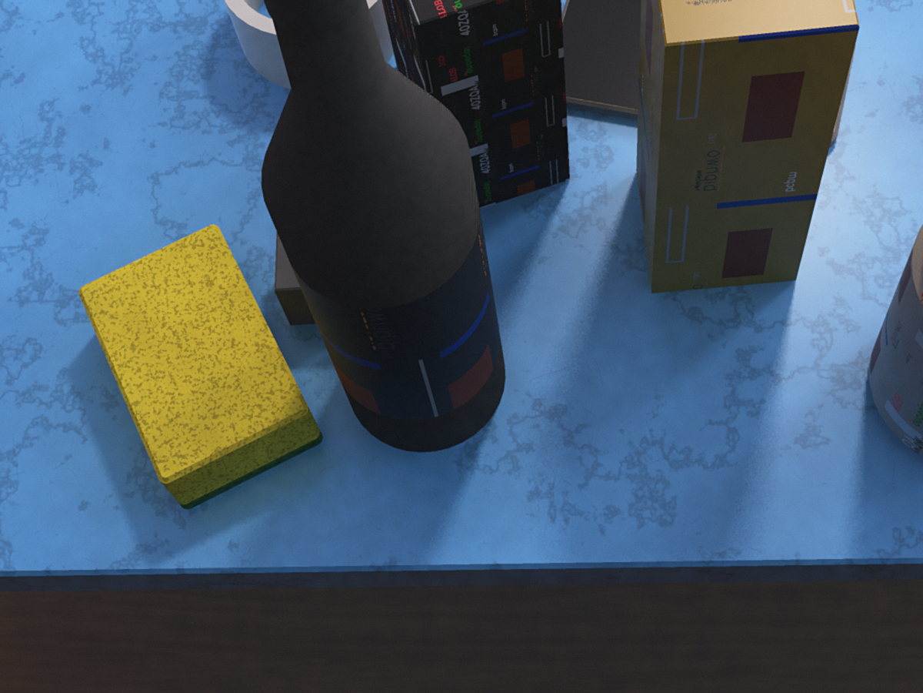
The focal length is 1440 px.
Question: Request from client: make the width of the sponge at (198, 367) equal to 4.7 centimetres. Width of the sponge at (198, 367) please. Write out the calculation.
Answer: Distance from the camera ≈ 65.3 cm
Edges: (126, 402), (269, 330)
Apparent size = √((269 - 126)² + (402 - 330)²) = 160 px
Actual size = distance from the camera · apparent size / focal length = 65.3 · 160 / 1440 = 7.3 cm
